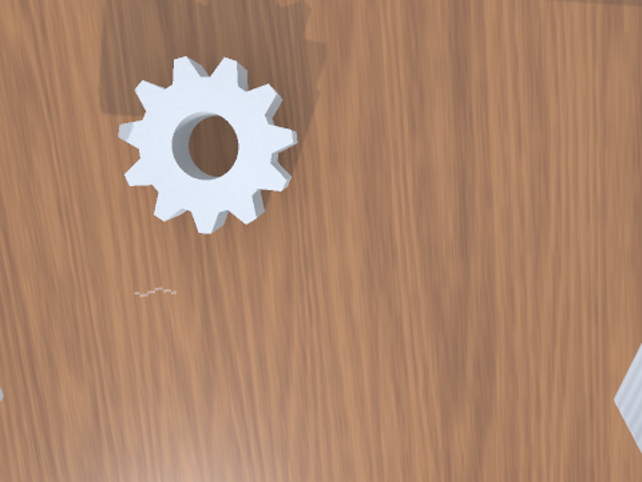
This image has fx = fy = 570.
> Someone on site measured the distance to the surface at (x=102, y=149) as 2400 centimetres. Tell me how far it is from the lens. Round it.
2400 centimetres can't be right. It looks like about 13 centimetres.
